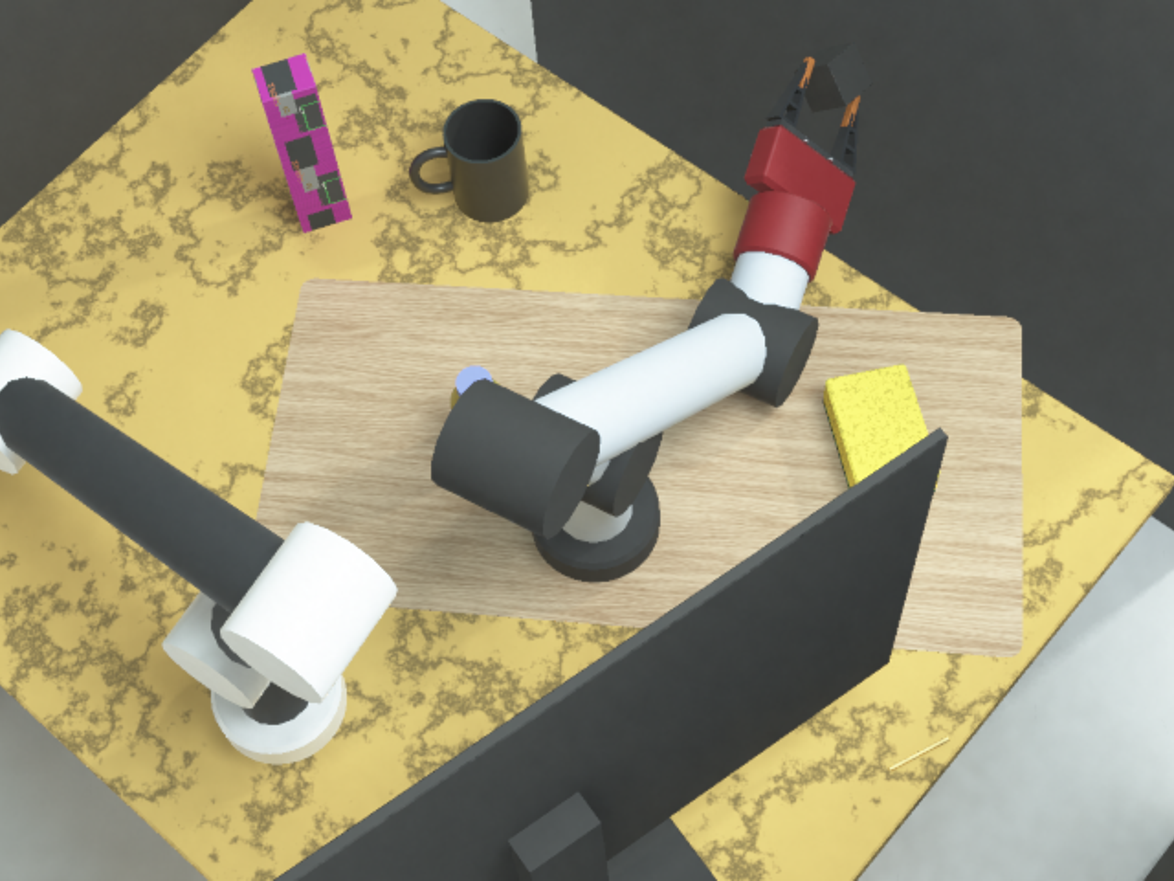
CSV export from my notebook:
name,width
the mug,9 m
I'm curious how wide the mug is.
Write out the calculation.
9 m can't be right, so I'll go by the picture.
Distance from the camera ≈ 173.4 cm
Opposite edges: (443, 136), (528, 183)
Apparent size = √((528 − 443)² + (183 − 136)²) = 97 px
Focal length ≈ 1920 px
Real size = distance from the camera × apparent size / focal length = 173.4 × 97 / 1920 = 8.8 cm
